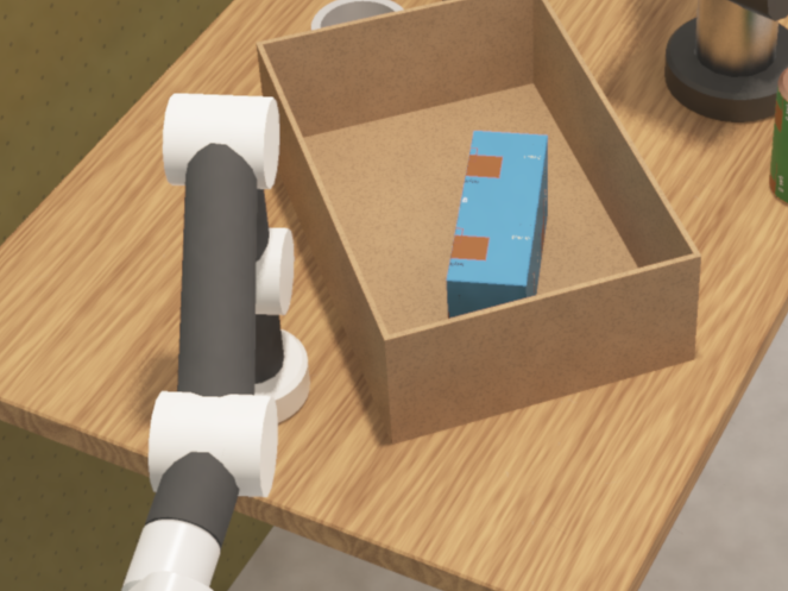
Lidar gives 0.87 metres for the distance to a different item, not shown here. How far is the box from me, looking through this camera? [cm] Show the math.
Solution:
Physical size ~ 7.4 cm
Opposite edges: (458, 221), (545, 233)
Size in the image = sqrt((545 - 458)**2 + (233 - 221)**2) = 88 px
Focal length ~ 2160 px
Distance from the camera = focal length * physical size / size in the image = 2160 * 7.4 / 88 = 181.6 cm
